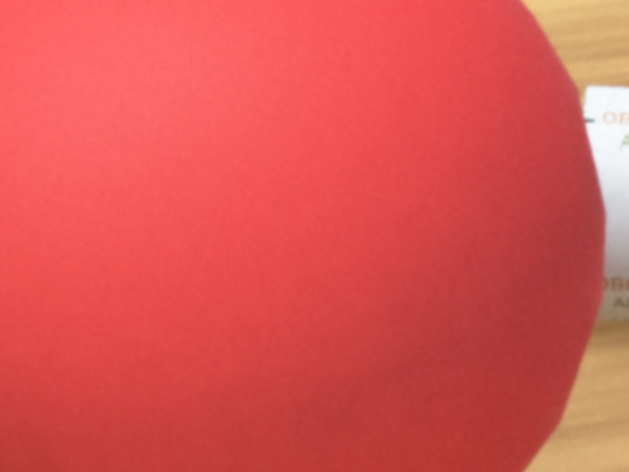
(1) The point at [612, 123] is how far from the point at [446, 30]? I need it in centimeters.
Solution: 7.6 centimetres.
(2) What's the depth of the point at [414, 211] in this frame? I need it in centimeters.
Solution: 55.4 centimetres.
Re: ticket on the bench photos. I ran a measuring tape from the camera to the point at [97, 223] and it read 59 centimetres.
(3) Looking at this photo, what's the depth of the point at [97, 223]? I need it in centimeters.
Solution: 59 centimetres.
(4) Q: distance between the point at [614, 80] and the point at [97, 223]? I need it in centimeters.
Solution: 17.7 centimetres.
